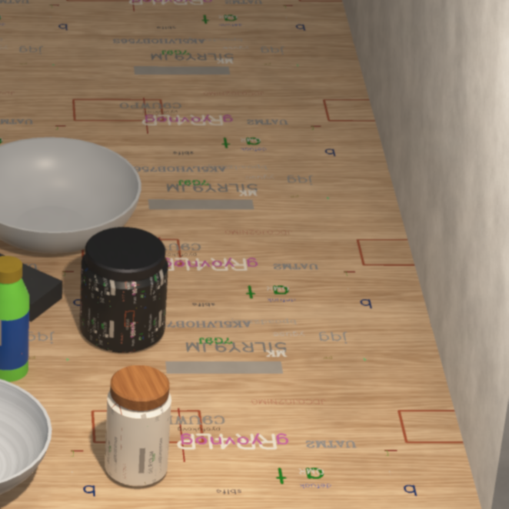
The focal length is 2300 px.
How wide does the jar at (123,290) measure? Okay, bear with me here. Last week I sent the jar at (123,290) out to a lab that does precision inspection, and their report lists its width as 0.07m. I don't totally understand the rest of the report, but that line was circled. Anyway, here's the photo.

The jar at (123,290) measures 0.07m across.

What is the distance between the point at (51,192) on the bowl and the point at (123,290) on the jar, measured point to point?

The vector from the point at (51,192) on the bowl to the point at (123,290) on the jar has a length of 0.25m.

